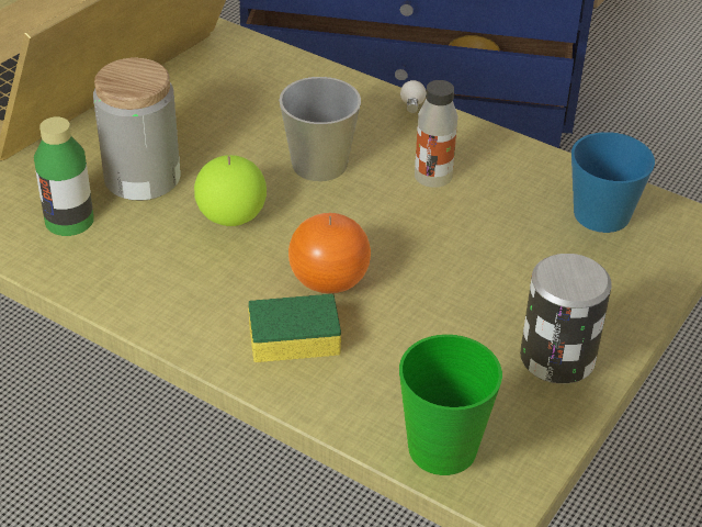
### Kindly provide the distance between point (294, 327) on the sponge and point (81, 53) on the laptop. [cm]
42 centimeters

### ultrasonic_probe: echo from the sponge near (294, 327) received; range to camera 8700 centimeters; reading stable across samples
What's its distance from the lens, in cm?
About 130 centimeters, going by the photo. Is 8700 centimeters a typo?

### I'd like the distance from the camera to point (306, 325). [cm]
130 centimeters

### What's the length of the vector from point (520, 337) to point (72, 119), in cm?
61 centimeters

